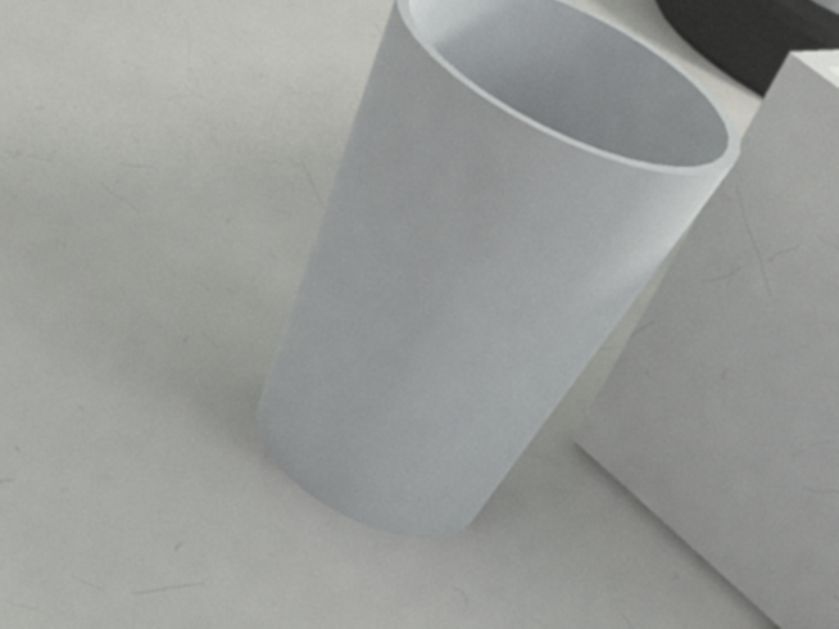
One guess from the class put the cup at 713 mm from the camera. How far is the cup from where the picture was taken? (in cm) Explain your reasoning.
Physical span ≈ 7.2 cm
Opposite edges: (323, 212), (623, 315)
Apparent span = √((623 − 323)² + (315 − 212)²) = 317 px
Focal length ≈ 2500 px
Distance from the camera = focal length × physical span / apparent span = 2500 × 7.2 / 317 = 56.8 cm
